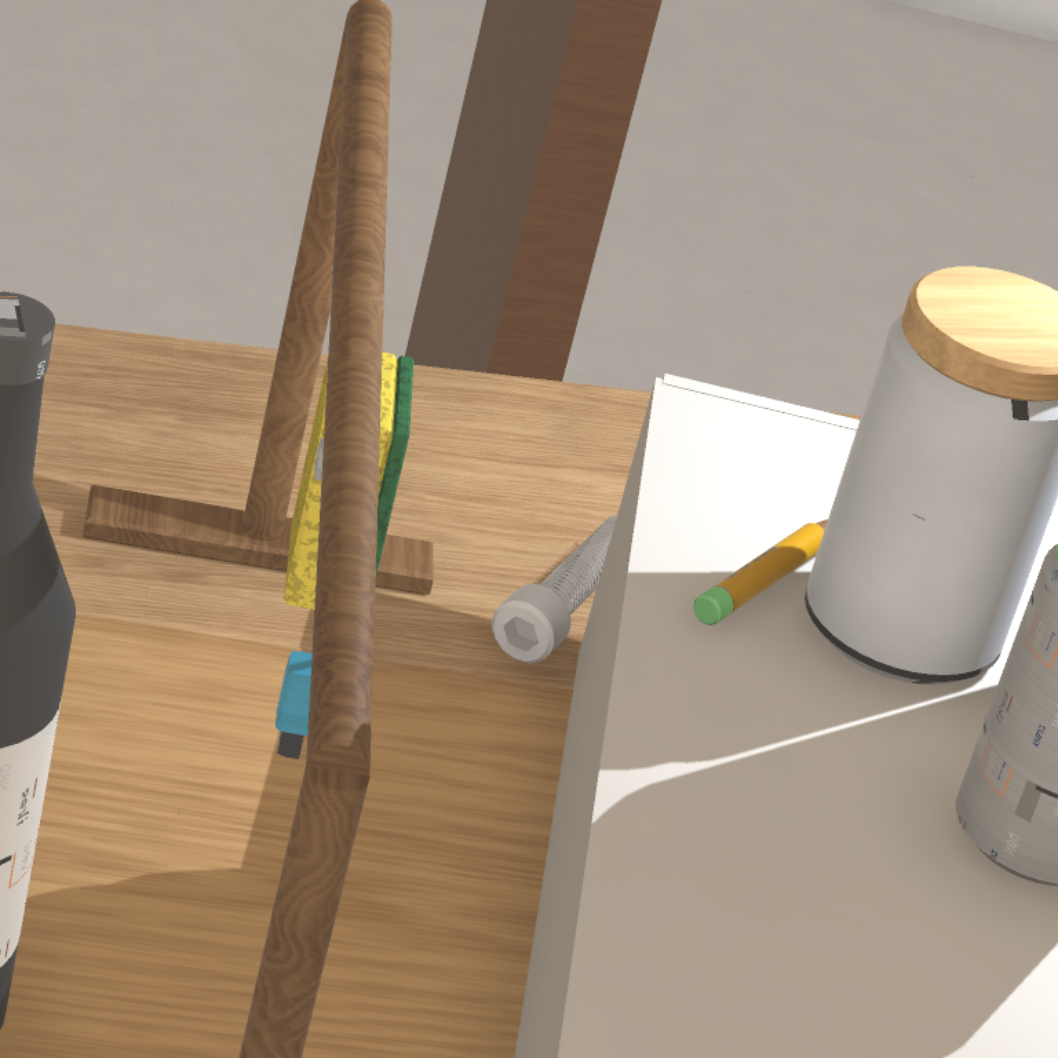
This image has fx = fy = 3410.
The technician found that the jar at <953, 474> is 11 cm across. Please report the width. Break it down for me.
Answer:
True span = 11.0 cm (as stated)
There's nothing to calculate: the width is 11.0 cm.
